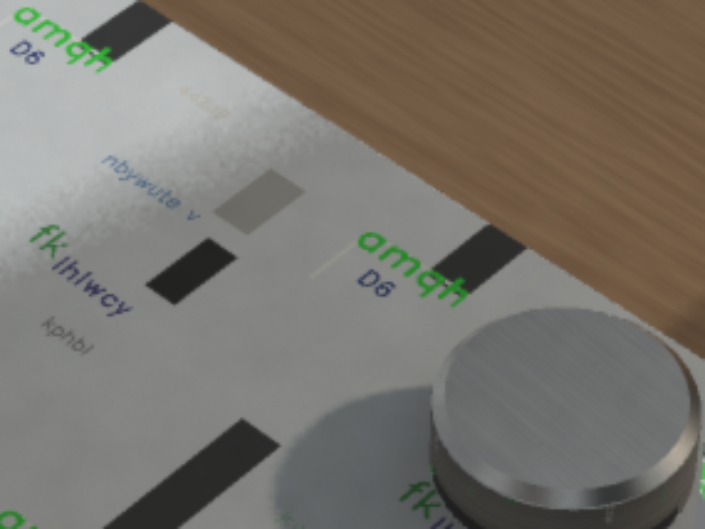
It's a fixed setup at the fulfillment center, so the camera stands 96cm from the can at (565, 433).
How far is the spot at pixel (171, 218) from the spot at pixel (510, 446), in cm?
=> 15.7
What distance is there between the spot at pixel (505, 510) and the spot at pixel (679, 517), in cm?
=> 5.7
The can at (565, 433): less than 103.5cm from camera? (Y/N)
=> Y
